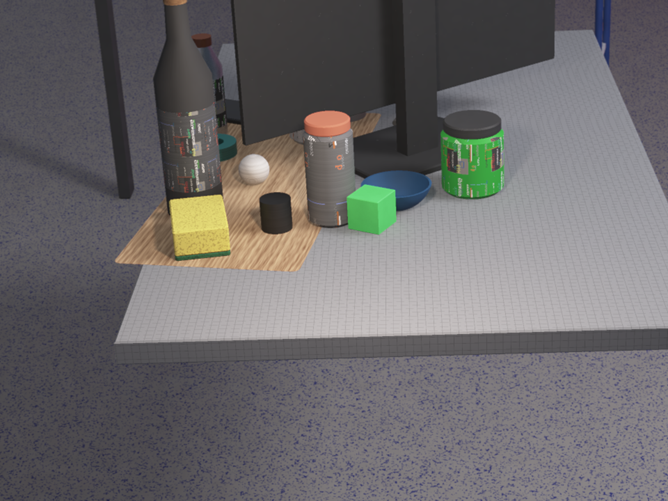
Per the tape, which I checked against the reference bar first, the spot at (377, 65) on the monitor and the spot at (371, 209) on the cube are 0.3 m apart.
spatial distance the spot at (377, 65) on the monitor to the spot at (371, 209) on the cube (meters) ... 0.3
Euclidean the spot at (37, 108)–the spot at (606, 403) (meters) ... 2.8
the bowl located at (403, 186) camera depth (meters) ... 2.2
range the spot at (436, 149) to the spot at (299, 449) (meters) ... 1
